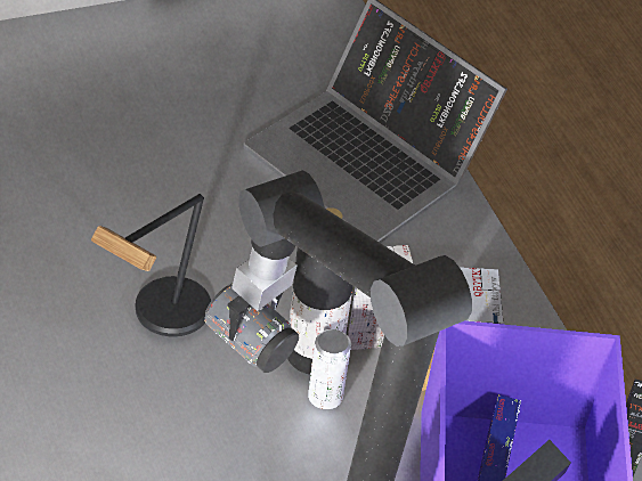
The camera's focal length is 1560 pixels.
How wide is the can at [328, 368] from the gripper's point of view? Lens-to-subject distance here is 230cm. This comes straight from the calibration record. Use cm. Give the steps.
Distance from the camera = 230.0 cm, as given
Opposite edges: (311, 366), (346, 371)
Apparent size = √((346 − 311)² + (371 − 366)²) = 35 px
True size = distance from the camera × apparent size ÷ focal length = 230.0 × 35 ÷ 1560 = 5.2 cm
